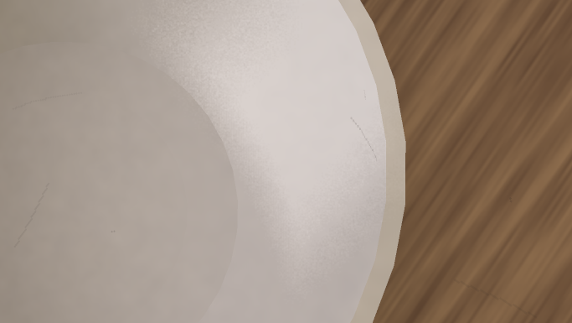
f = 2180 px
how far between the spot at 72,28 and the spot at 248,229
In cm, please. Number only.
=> 4.7
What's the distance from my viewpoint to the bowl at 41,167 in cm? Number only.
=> 37.4
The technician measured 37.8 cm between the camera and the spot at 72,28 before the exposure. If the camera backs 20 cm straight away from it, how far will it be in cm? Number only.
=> 57.8
